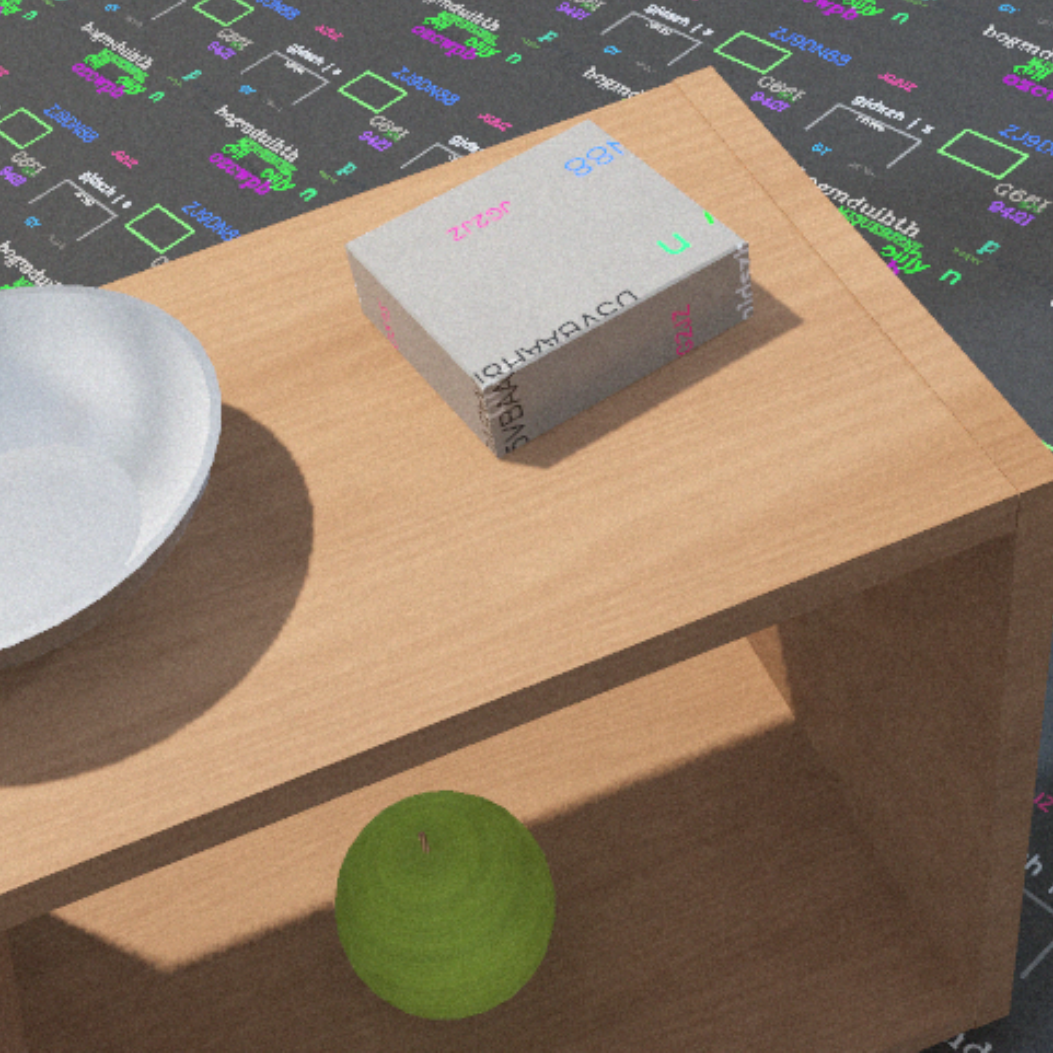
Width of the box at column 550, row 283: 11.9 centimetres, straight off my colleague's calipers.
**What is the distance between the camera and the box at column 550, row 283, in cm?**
62.1 centimetres

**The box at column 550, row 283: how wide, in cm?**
11.9 centimetres

